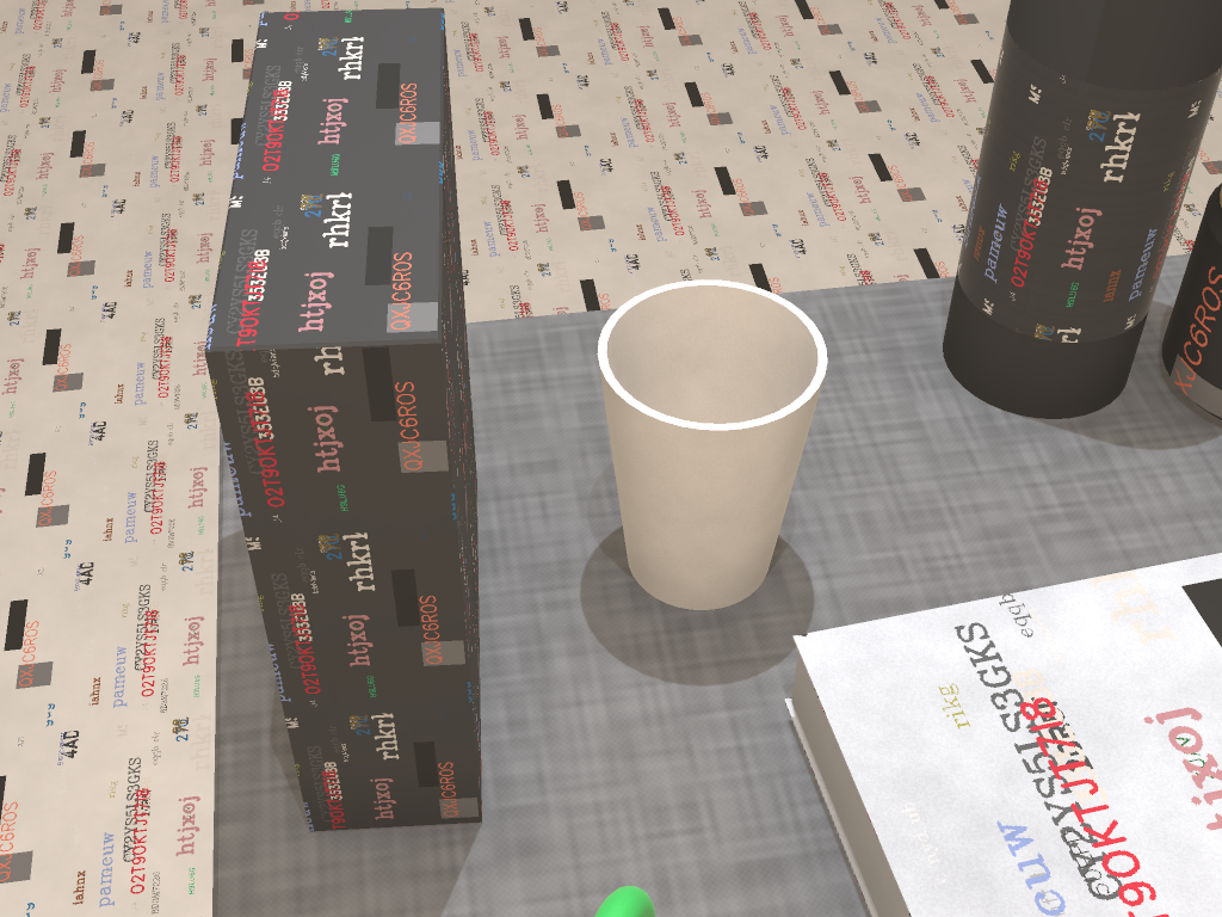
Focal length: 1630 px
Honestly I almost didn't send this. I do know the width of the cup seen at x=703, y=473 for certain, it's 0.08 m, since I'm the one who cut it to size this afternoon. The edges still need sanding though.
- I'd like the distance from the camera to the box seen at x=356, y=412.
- 0.477 m
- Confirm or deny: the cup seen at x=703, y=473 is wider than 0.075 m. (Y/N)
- Y
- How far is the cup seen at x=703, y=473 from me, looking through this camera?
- 0.636 m
